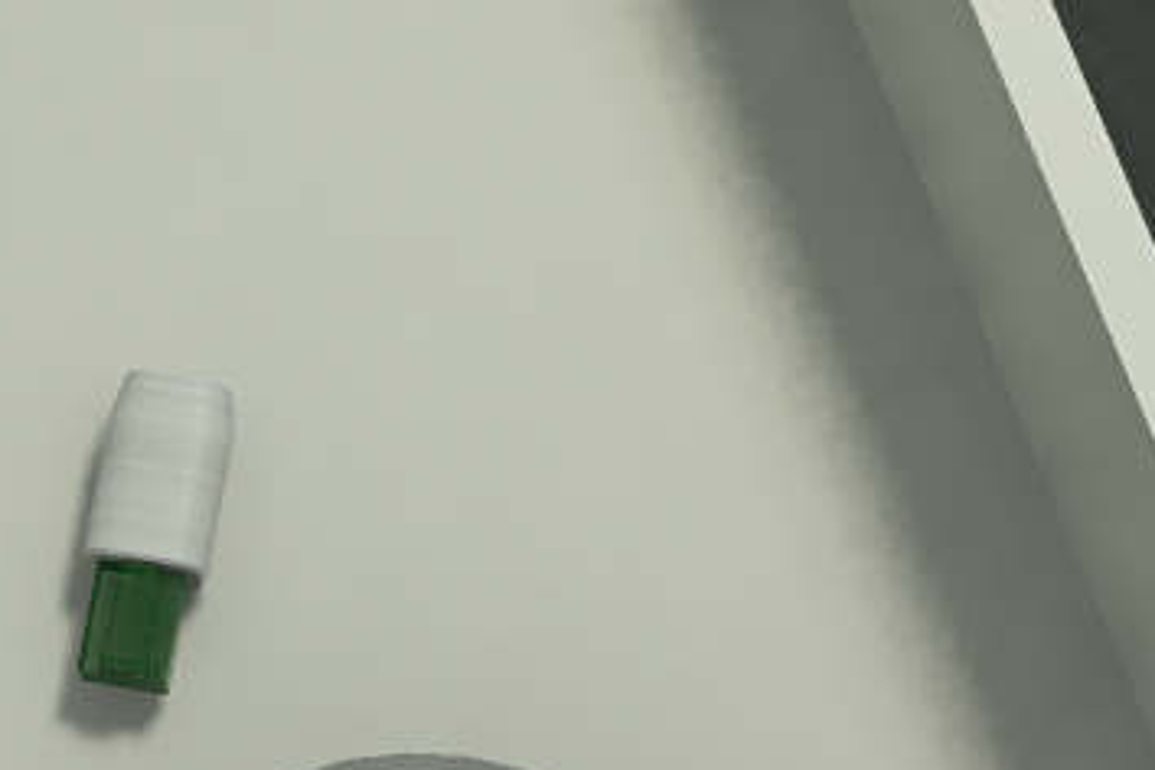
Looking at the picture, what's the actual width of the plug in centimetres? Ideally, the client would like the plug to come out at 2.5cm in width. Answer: approximately 1.6cm
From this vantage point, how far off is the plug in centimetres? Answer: approximately 74cm
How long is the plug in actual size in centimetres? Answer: approximately 4.2cm
